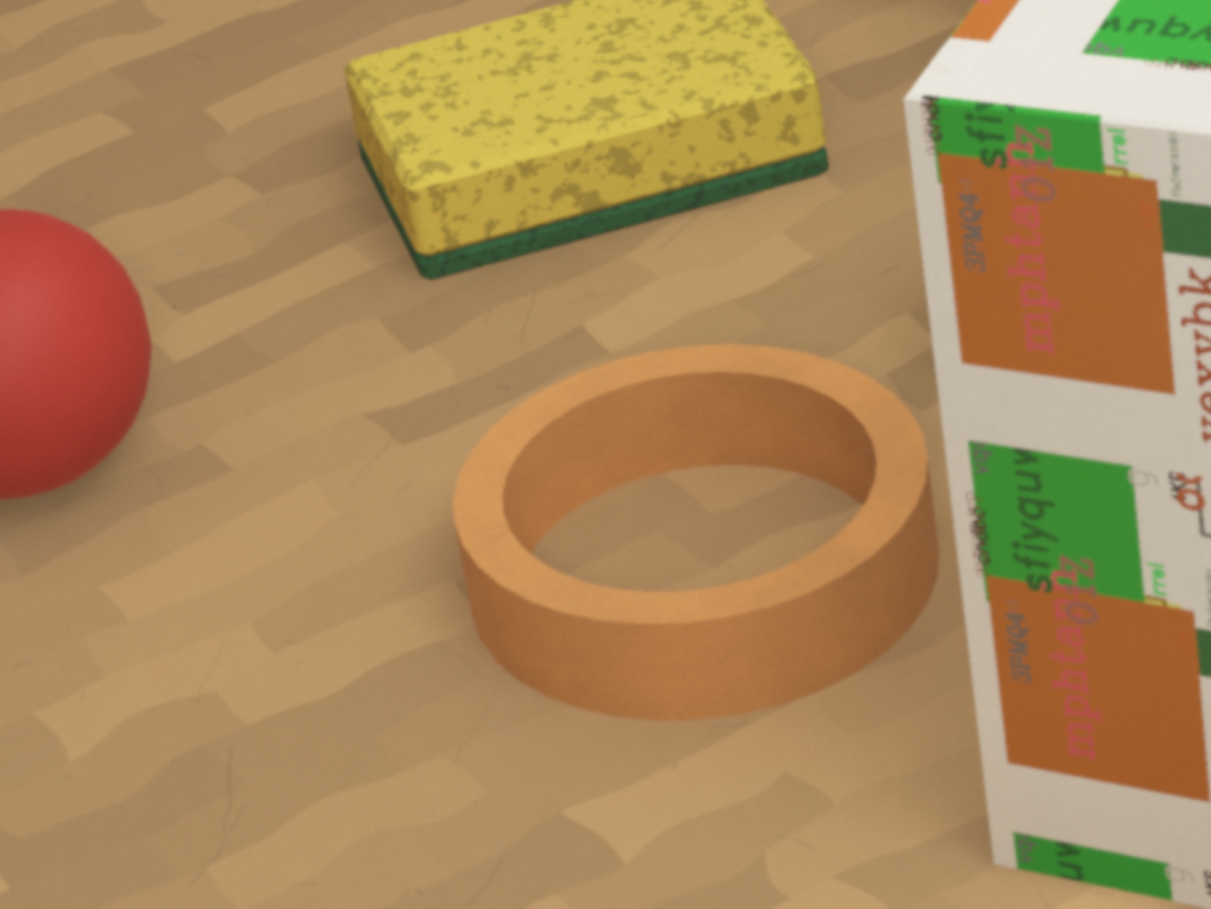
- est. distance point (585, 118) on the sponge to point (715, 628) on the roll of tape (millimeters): 191
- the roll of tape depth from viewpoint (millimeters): 887
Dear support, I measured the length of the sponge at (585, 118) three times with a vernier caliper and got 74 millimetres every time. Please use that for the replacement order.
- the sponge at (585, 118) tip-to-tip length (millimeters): 74
